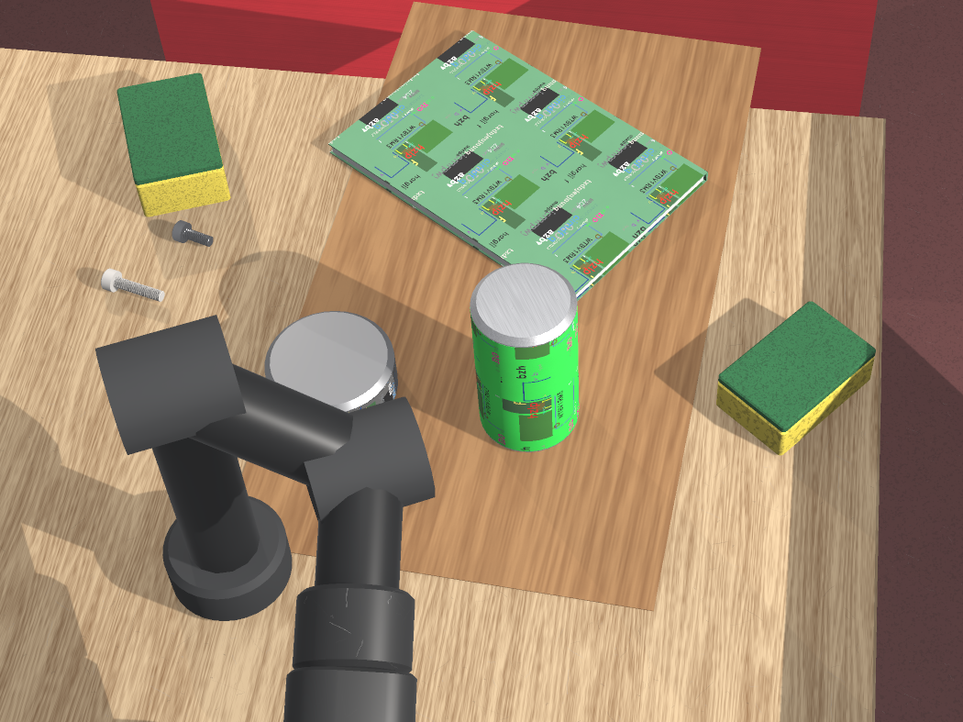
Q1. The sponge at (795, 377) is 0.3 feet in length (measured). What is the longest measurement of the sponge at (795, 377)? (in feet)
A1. 0.3 feet

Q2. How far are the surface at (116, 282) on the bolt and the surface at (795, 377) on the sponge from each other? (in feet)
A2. 1.5 feet

